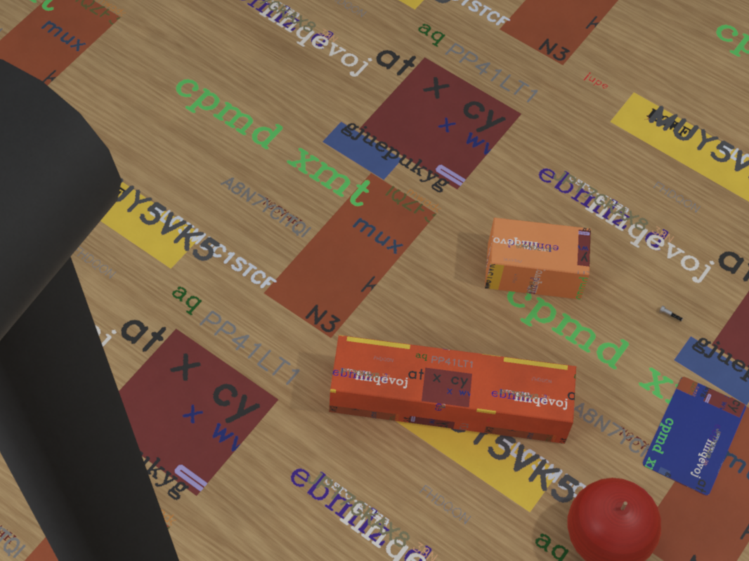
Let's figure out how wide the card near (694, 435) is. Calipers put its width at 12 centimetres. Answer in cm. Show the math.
Real span ≈ 12.0 cm (from the question)
No estimate is needed, so the answer is 12.0 cm.
